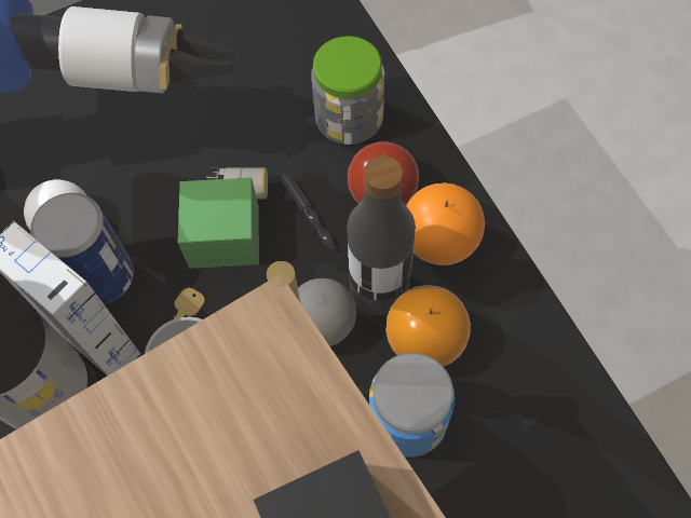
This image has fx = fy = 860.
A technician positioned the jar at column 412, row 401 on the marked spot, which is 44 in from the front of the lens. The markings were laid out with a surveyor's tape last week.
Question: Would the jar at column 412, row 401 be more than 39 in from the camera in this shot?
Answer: Yes

